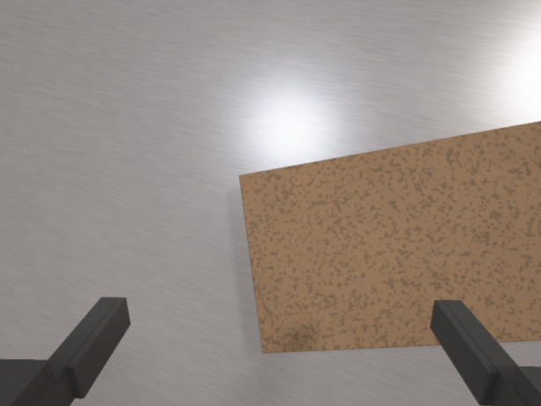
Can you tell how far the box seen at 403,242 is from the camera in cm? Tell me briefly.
The camera depth at the box seen at 403,242 is 17.2cm.
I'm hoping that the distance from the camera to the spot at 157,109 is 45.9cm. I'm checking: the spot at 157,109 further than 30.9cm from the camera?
no
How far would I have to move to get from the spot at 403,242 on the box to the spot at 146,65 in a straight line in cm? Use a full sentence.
A straight line from the spot at 403,242 on the box to the spot at 146,65 would be 21cm long.
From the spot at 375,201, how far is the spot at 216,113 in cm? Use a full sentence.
In the real scene, the spot at 375,201 and the spot at 216,113 are separated by 12cm, point to point.
